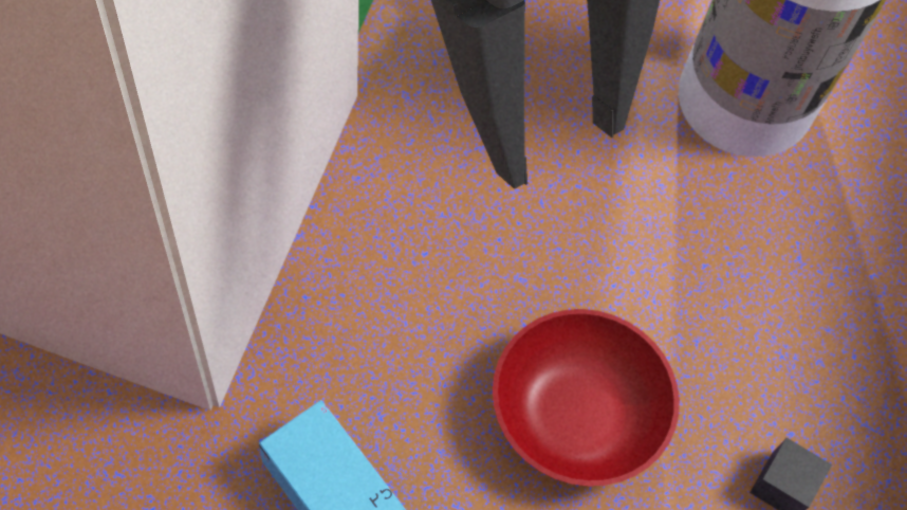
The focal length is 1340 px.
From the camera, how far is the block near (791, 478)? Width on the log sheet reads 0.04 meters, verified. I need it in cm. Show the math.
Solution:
Actual span ≈ 4.0 cm (your figure)
Opposite edges: (765, 463), (815, 493)
Apparent span = √((815 − 765)² + (493 − 463)²) = 58 px
Distance = focal length × actual span ÷ apparent span = 1340 × 4.0 ÷ 58 = 92.4 cm
